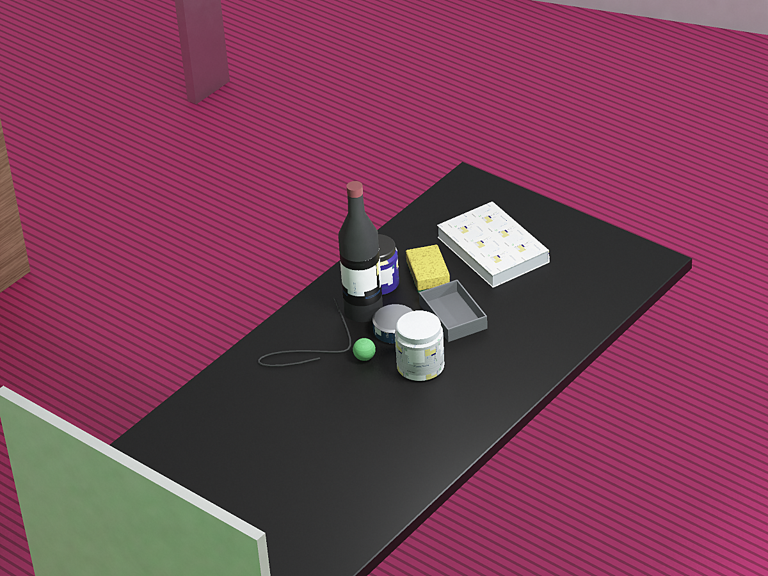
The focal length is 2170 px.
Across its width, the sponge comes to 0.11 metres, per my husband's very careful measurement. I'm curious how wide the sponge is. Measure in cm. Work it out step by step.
Physical size ≈ 11.0 cm (given)
No estimate is needed, so the answer is 11.0 cm.
